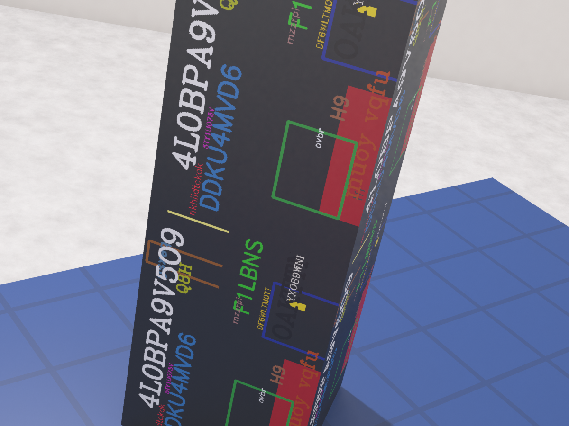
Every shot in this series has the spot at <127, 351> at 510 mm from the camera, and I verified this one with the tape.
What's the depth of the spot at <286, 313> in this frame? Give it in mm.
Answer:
399
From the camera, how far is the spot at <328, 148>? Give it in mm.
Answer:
360
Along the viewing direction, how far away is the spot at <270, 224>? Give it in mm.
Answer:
383
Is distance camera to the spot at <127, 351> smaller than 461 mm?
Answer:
No.
